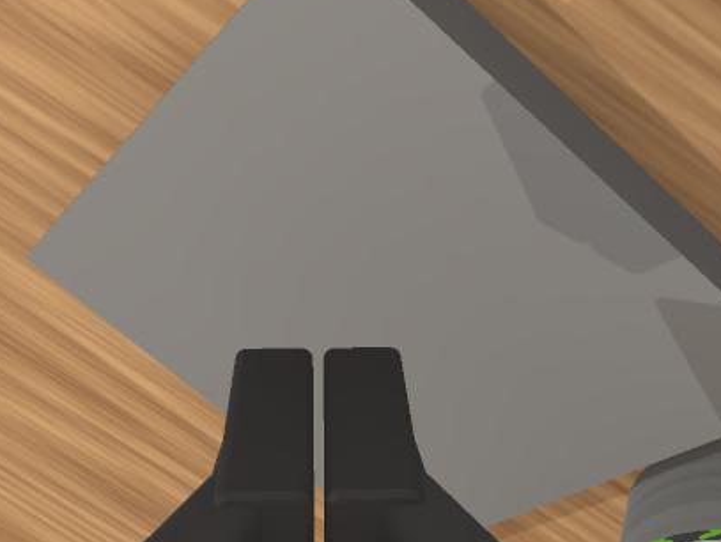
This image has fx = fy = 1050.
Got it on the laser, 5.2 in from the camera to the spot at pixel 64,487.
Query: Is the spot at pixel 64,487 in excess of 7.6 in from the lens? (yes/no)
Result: No.
